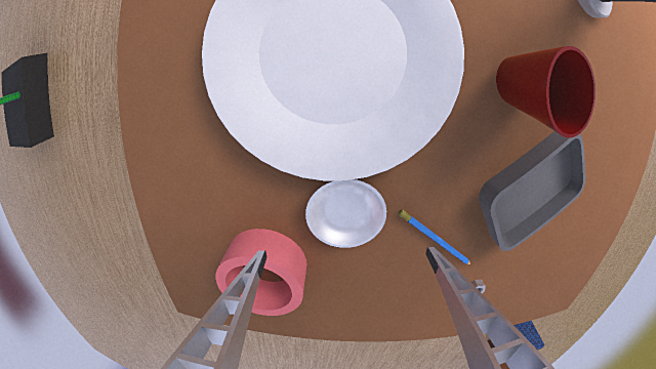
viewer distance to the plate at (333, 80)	199 millimetres.
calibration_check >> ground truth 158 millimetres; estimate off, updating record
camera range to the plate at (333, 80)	158 millimetres.
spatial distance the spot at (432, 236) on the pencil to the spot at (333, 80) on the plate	156 millimetres.
